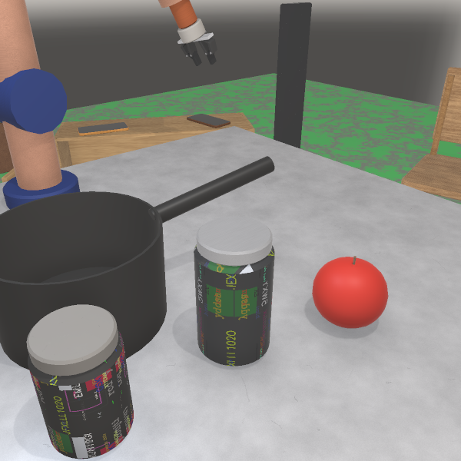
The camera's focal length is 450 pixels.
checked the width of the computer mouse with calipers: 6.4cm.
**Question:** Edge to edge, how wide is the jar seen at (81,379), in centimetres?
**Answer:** about 6.9cm

